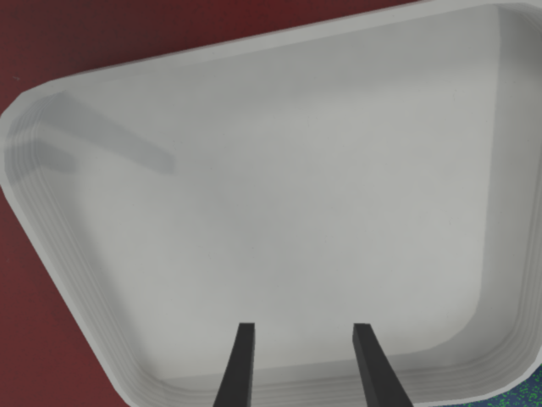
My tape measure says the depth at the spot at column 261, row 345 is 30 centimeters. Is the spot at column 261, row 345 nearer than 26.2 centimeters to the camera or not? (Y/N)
N
